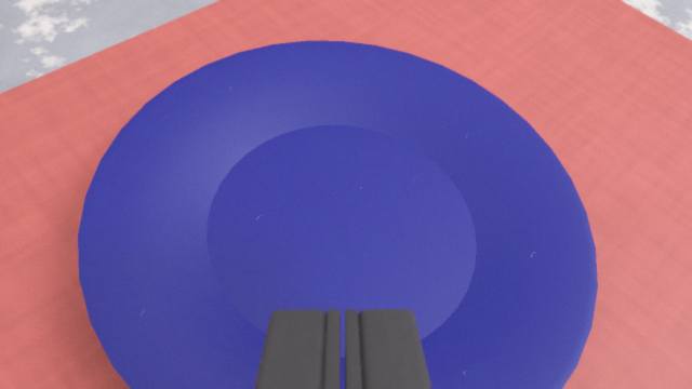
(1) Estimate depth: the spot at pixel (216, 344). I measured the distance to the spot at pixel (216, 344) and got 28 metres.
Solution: About 0.158 metres, going by the photo. Is 28 metres a typo?
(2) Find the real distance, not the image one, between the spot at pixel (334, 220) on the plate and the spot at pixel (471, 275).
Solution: Looks like 0.053 metres.
